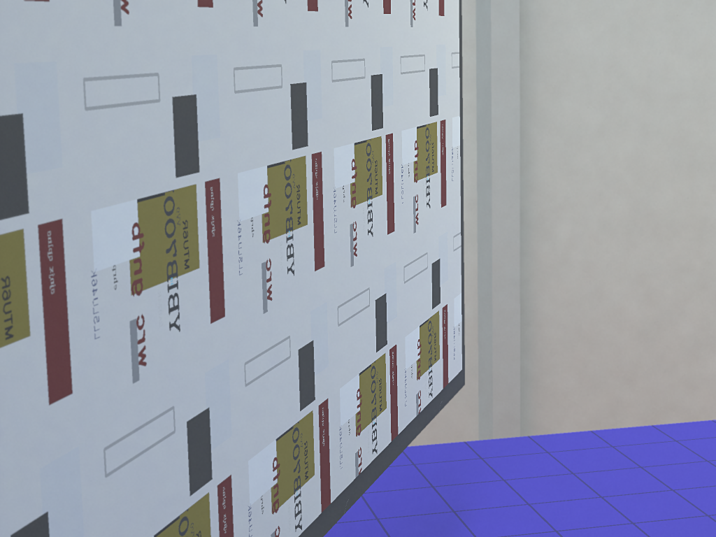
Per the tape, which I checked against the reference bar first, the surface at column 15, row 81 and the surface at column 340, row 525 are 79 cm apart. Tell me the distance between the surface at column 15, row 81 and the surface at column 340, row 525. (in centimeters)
79
